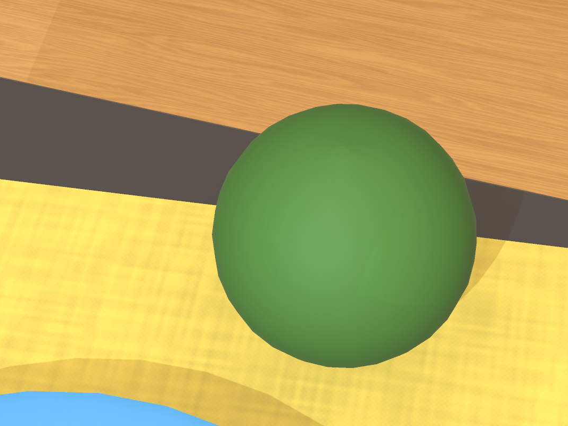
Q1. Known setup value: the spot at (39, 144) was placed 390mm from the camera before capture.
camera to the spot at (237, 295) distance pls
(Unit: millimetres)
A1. 308mm.

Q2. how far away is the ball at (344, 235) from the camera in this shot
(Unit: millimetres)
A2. 289mm.

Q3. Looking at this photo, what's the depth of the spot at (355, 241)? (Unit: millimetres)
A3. 289mm.

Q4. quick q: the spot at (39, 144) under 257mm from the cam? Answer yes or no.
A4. No.

